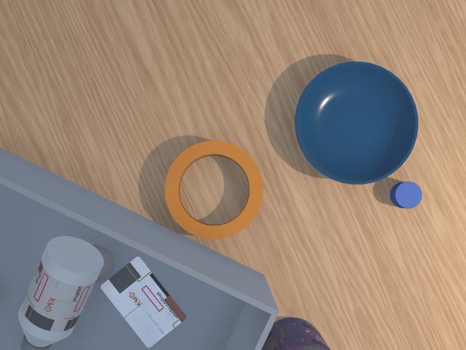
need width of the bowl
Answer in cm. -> 13
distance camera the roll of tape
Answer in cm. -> 64.6
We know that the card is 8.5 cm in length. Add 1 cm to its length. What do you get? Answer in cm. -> 9.5
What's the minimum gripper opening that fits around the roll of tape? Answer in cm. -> 10.4
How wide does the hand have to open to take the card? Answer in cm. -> 5.3
